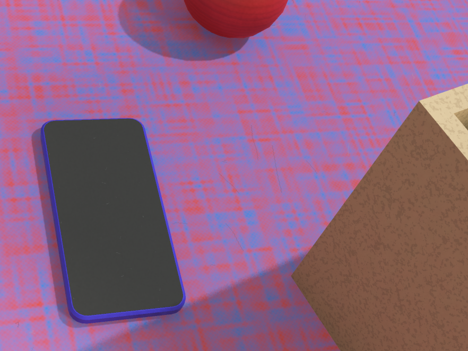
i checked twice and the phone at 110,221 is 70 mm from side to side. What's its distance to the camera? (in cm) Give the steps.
Physical size = 7.0 cm (given)
Edge pixels: (55, 226), (164, 208)
Apparent size = sqrt((164 - 55)^2 + (226 - 208)^2) = 110 px
Focal length ≈ 760 px
Depth = focal length * physical size / apparent size = 760 * 7.0 / 110 = 48.4 cm
